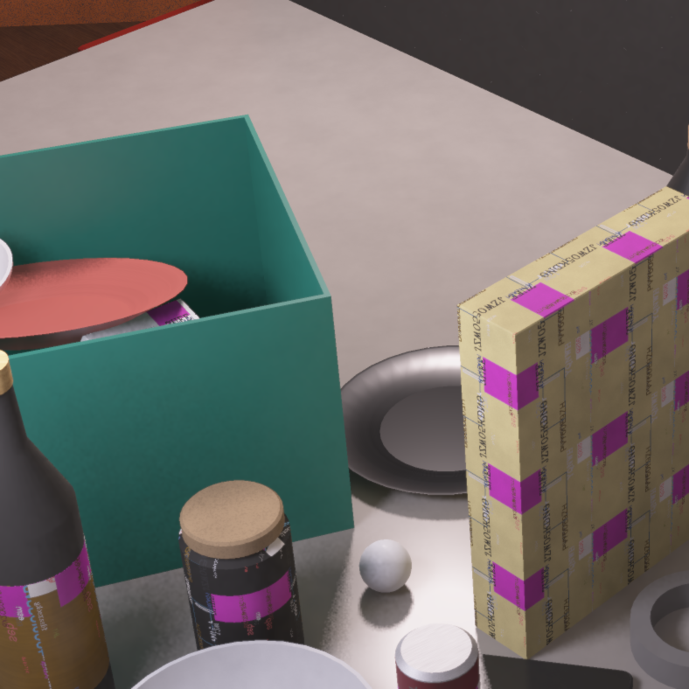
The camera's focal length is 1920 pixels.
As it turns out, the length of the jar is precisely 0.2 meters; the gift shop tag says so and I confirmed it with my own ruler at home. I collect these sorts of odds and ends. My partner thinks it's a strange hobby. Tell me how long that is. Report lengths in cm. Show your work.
True size: about 20.0 cm (given)
There's nothing to calculate: the length is 20.0 cm.
